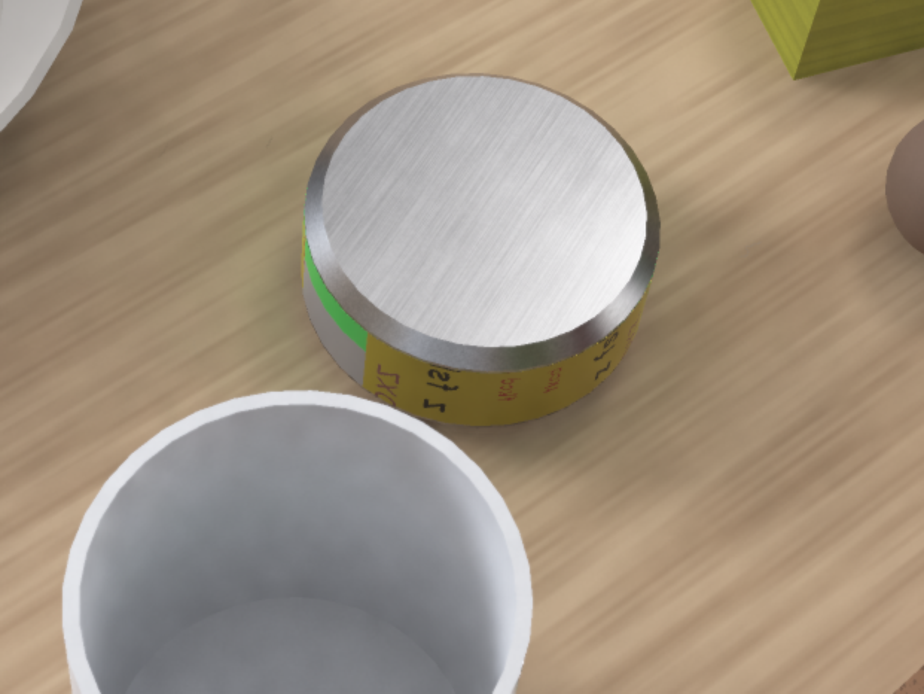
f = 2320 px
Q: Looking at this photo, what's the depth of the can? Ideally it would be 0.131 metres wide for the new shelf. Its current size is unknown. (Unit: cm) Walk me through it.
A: Real size ≈ 8.3 cm
Edges: (303, 231), (653, 270)
Apparent size = sqrt((653 - 303)^2 + (270 - 231)^2) = 352 px
Depth = focal length * real size / apparent size = 2320 * 8.3 / 352 = 54.7 cm
